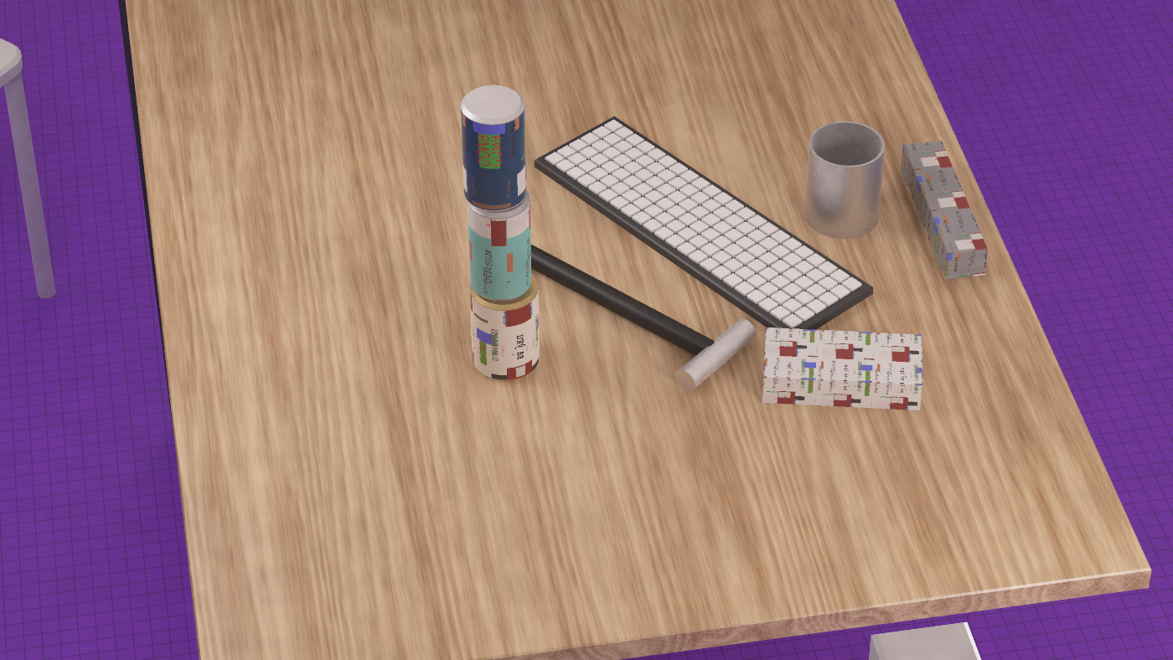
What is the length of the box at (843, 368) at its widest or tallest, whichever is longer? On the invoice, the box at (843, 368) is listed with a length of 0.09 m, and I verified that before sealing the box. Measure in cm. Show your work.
Real size = 9.0 cm, as given
So the length is 9.0 cm.
